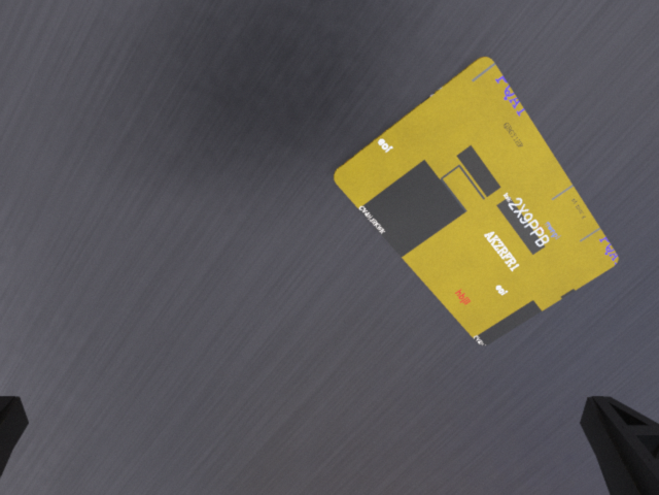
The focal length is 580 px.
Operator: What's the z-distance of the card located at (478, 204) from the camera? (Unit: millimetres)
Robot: 175 mm
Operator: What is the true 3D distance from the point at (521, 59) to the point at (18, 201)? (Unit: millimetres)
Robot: 146 mm
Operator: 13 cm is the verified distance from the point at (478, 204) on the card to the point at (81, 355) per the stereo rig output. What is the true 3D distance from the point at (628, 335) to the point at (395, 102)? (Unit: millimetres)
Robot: 116 mm
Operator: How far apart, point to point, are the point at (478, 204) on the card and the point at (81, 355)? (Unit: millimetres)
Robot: 130 mm
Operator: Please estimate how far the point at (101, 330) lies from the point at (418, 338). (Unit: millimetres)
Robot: 100 mm
